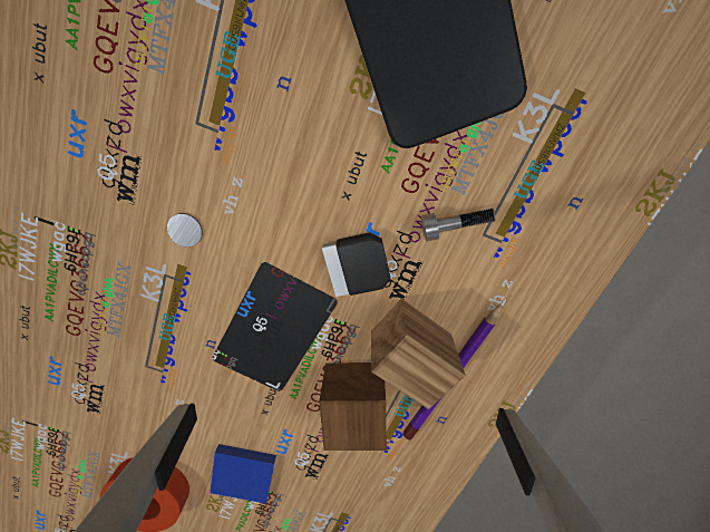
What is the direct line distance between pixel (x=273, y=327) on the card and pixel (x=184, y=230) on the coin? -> ~82 mm
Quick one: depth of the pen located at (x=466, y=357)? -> ~258 mm
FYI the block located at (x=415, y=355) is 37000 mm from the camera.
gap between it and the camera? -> 37000 mm can't be right. It looks like about 215 mm.
